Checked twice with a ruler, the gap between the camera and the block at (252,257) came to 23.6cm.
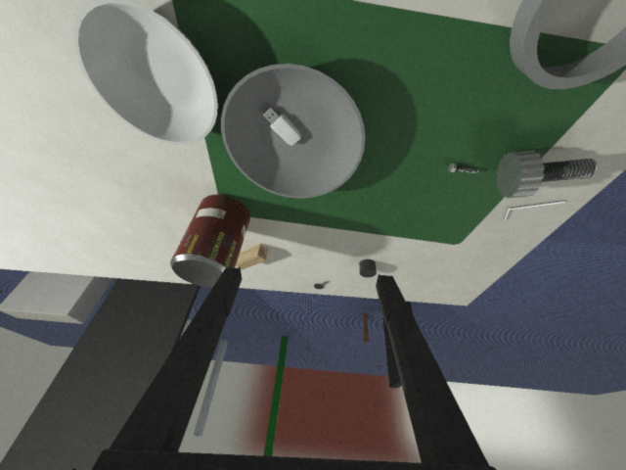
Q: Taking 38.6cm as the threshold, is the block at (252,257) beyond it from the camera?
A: no
